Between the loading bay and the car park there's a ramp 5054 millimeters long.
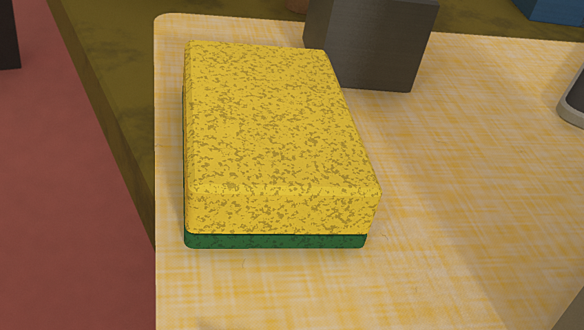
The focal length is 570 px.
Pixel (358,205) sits 181 millimeters from the camera.
